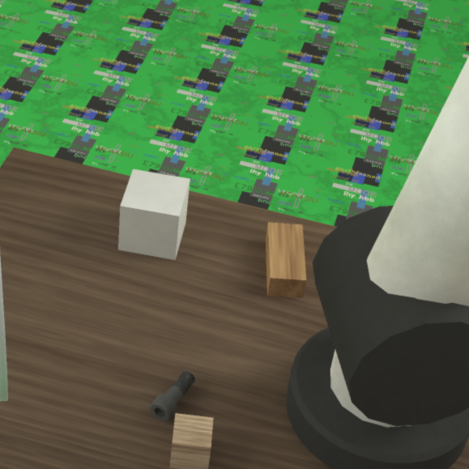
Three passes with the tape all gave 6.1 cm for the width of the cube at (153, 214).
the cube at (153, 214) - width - 6.1 cm
